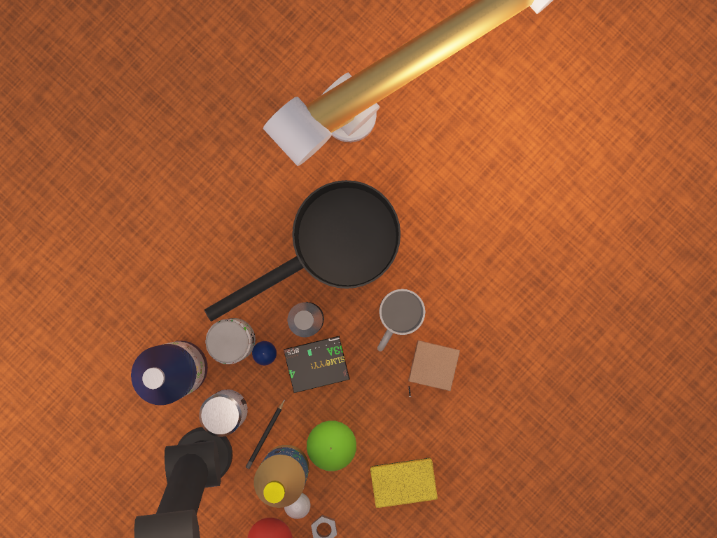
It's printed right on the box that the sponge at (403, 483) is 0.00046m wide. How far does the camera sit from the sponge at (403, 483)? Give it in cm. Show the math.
0.00046m can't be right, so I'll go by the picture.
Real span ~ 6.7 cm
Endpoints: (400, 461), (406, 503)
Span in pixels = sqrt((406 - 400)**2 + (503 - 461)**2) = 42 px
Focal length ~ 1500 px
Distance from the camera = focal length * real span / span in pixels = 1500 * 6.7 / 42 = 239.3 cm
